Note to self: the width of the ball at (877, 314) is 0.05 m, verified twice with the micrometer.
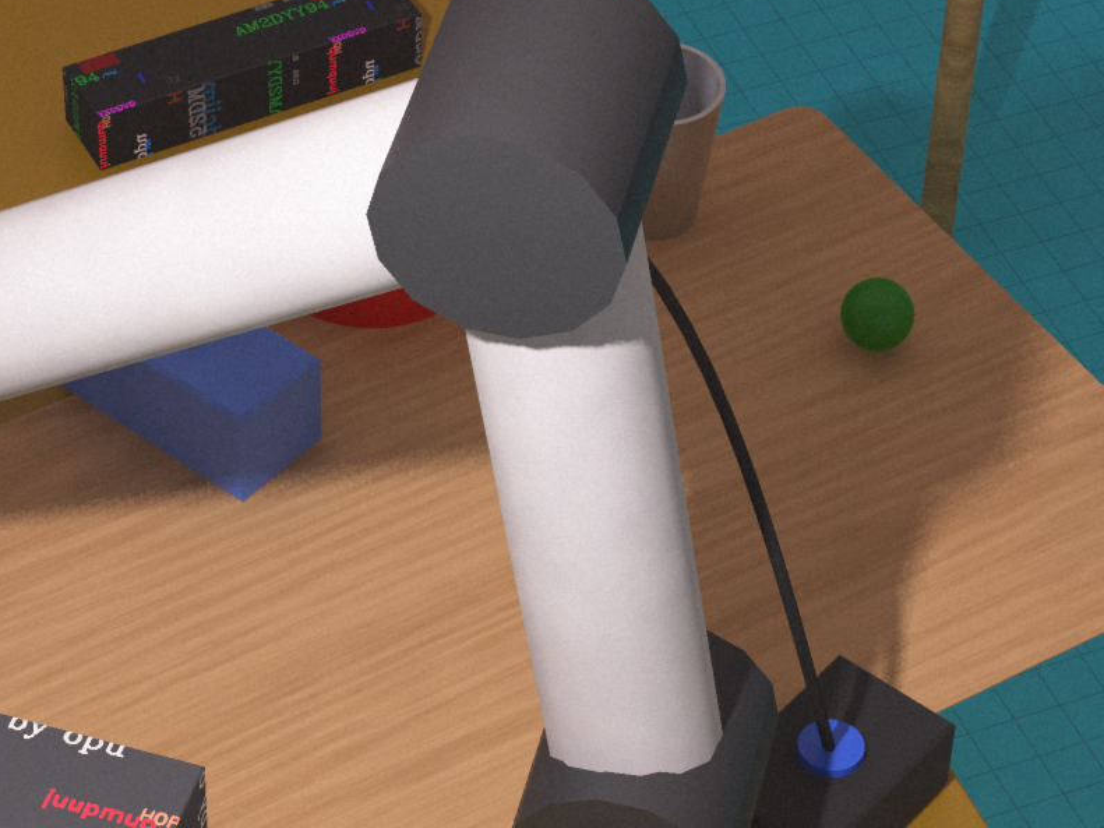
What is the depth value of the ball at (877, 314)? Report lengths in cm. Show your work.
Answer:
Physical size ≈ 5.0 cm (your figure)
Edge pixels: (851, 288), (903, 340)
Size in pixels = √((903 − 851)² + (340 − 288)²) = 74 px
Focal length ≈ 4020 px
Distance from the camera = focal length × physical size ÷ size in pixels = 4020 × 5.0 ÷ 74 = 271.6 cm
